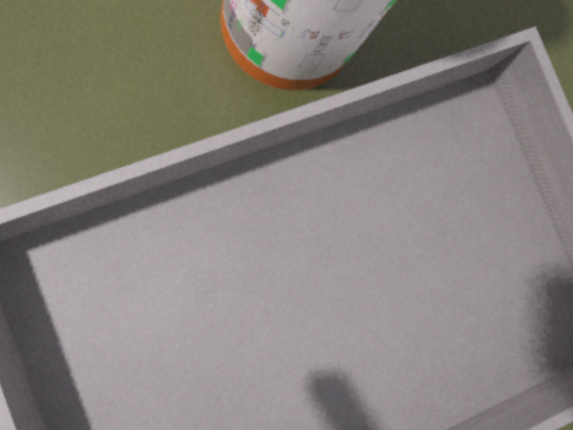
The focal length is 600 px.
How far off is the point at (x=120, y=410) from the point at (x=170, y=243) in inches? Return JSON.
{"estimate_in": 2.9}

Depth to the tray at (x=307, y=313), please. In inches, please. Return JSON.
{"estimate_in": 11}

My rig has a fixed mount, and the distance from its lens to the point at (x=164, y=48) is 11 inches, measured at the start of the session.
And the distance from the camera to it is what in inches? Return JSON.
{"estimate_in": 11}

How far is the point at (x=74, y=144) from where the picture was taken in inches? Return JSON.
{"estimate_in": 10.5}

